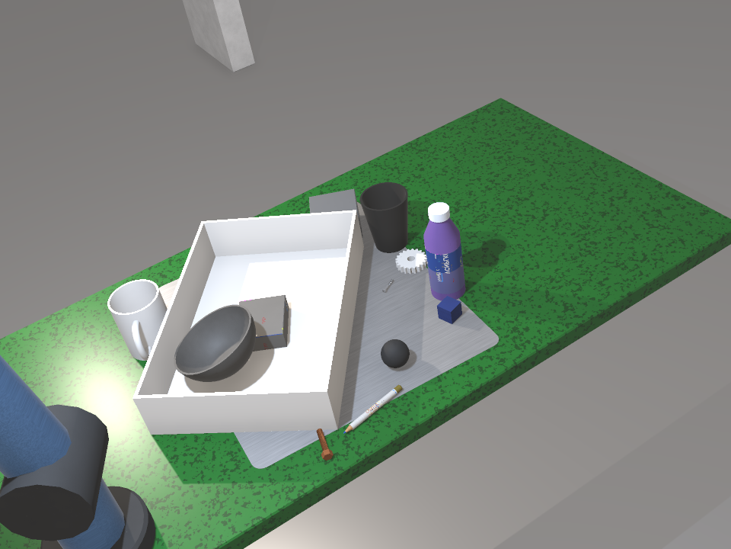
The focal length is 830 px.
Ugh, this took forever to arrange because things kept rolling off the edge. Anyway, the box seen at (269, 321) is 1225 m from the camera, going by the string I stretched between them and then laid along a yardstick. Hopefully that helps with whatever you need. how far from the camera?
I think there's been a mix-up: it looks like 1225 mm, not 1225 m.
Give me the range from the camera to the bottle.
1184 mm
